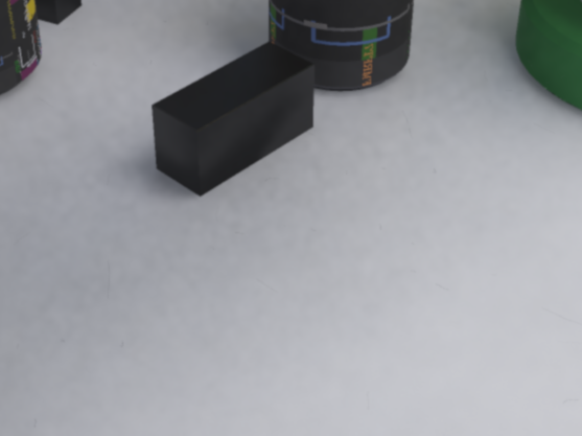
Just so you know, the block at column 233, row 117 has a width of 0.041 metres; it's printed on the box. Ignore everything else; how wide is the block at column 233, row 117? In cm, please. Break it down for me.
Real span = 4.1 cm, as given
No estimate is needed, so the answer is 4.1 cm.
